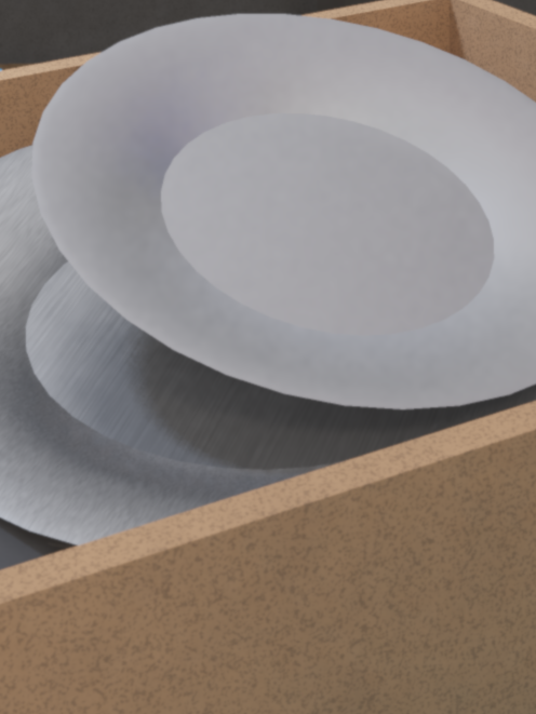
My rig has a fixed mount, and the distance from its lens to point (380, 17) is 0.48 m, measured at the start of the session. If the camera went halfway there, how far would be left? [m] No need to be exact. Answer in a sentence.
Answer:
Going by the figure you gave, it's 0.24 m.
